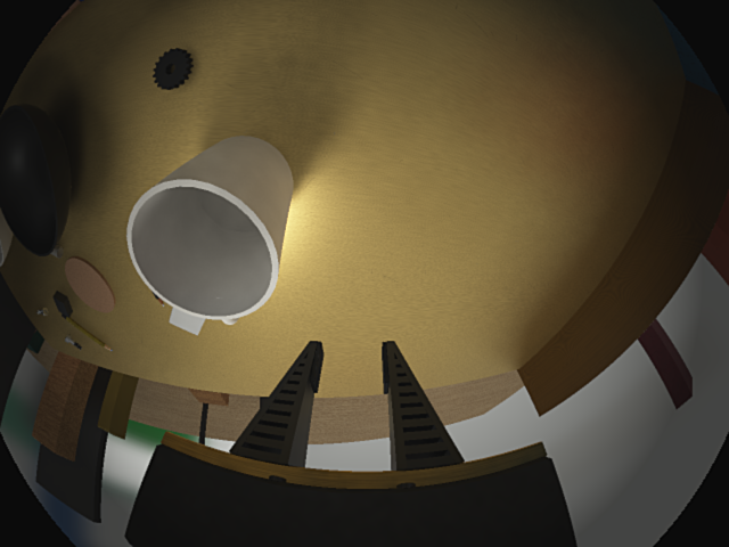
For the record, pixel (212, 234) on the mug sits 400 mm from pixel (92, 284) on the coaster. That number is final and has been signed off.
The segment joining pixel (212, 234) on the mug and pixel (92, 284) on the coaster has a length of 400 mm.
